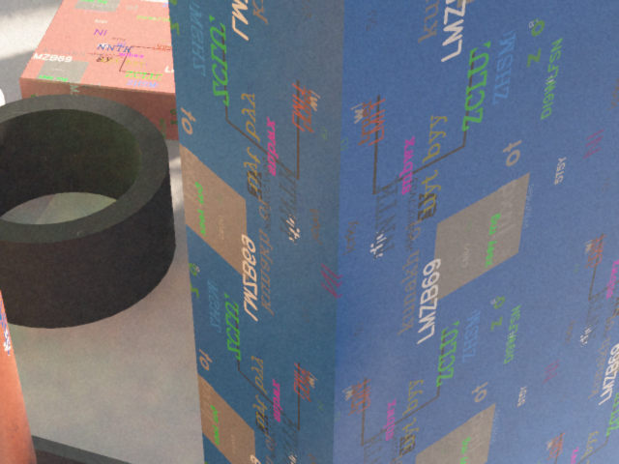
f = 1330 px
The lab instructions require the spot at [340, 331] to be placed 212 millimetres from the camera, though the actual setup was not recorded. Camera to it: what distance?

The spot at [340, 331] sits about 266 millimetres away.

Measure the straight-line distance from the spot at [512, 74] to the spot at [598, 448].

169 millimetres or so.

